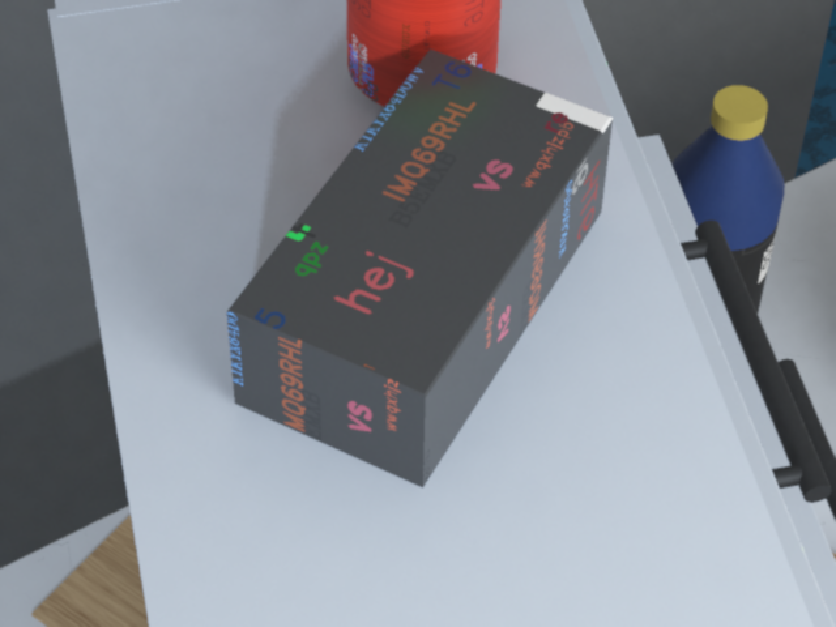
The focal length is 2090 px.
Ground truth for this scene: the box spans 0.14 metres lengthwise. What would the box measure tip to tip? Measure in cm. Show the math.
Real span: about 14.0 cm (from the question)
There's nothing to calculate: the length is 14.0 cm.
